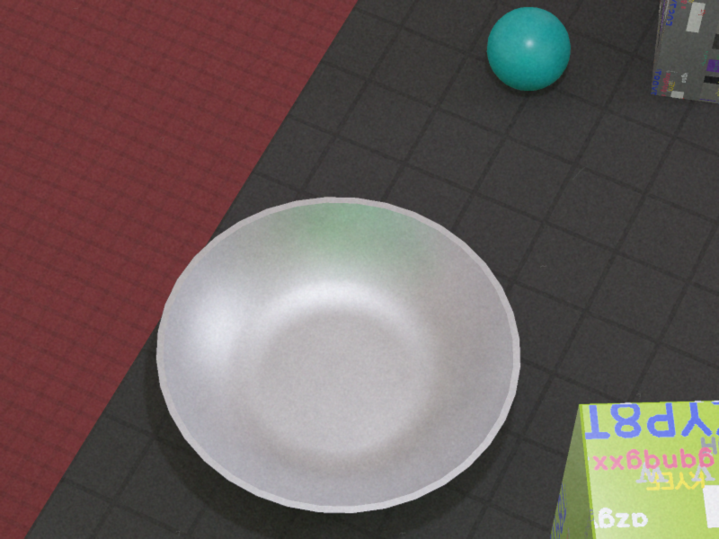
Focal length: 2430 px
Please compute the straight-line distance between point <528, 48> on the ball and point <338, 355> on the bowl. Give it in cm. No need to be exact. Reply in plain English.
The distance is about 18 cm.

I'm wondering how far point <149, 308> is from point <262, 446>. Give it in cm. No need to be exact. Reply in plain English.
They're about 101 cm apart.

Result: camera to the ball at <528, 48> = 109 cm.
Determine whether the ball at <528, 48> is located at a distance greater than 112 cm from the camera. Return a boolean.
false

